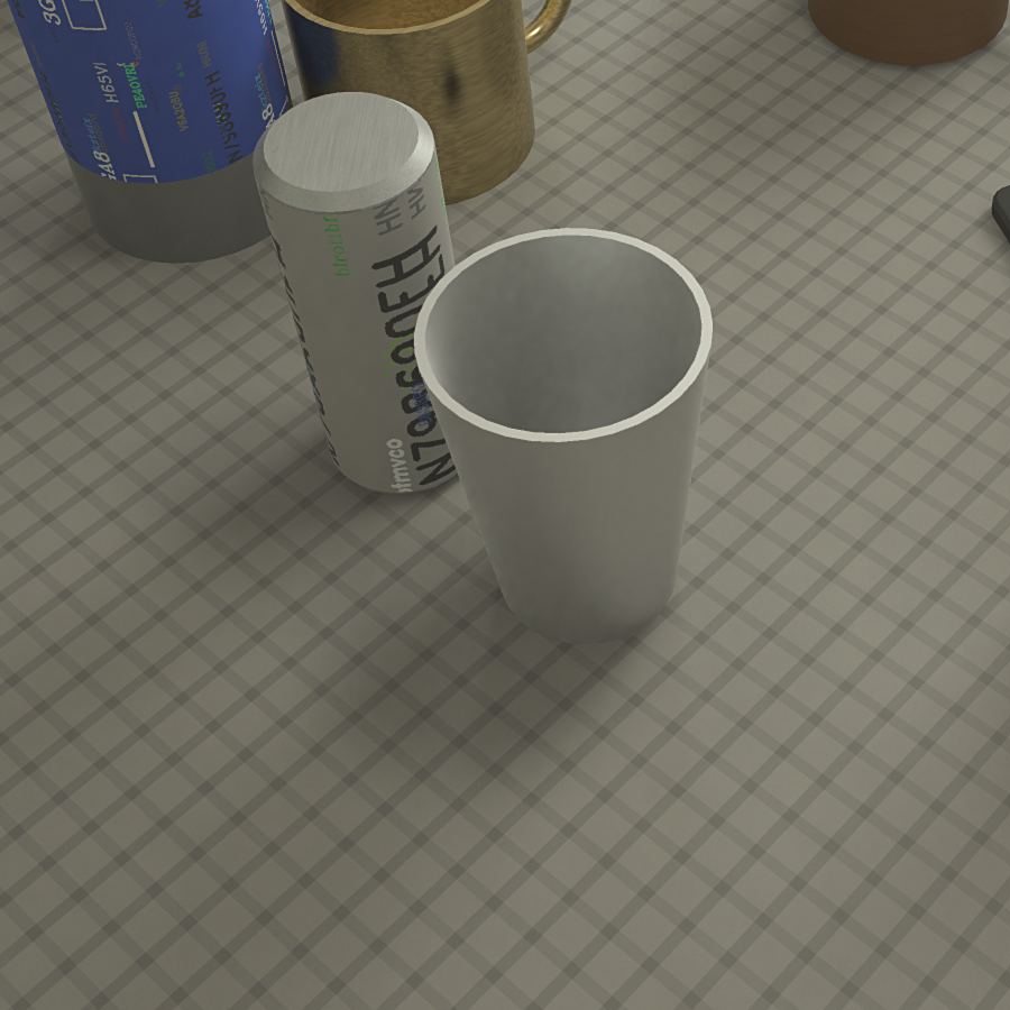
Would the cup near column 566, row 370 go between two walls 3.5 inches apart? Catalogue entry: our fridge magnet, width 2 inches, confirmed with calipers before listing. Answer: yes
